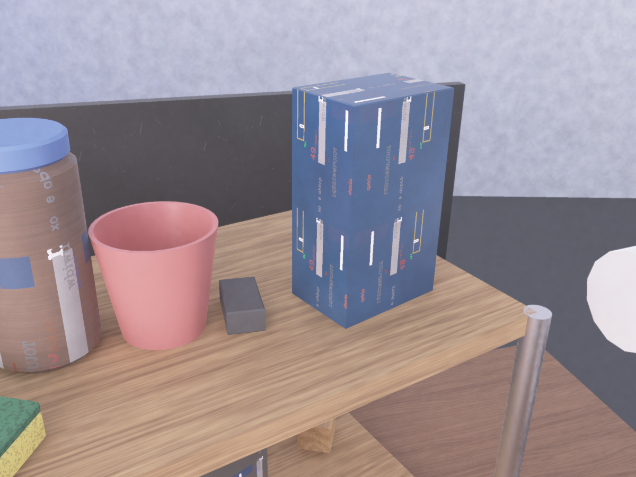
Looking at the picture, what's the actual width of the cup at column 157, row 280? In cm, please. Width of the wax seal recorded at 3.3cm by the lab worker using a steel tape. roughly 7.1 cm
